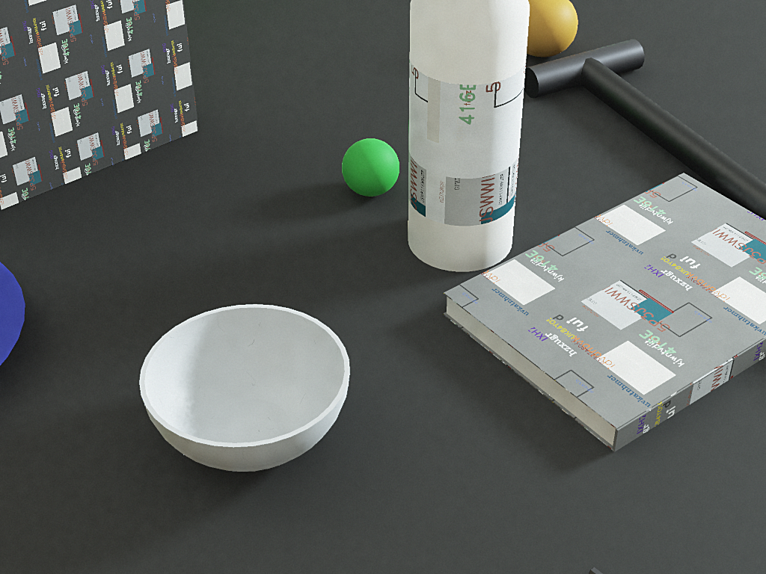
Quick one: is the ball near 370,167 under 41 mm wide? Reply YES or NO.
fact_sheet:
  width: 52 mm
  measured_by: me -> NO
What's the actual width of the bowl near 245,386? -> 147 mm
